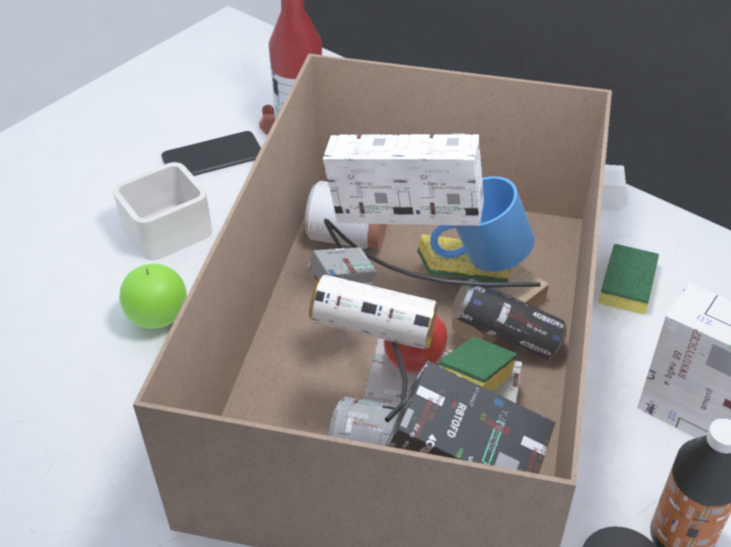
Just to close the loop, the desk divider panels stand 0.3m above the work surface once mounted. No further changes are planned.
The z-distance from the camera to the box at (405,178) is 1.101m.
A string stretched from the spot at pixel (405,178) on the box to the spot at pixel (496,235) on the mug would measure 0.132m.
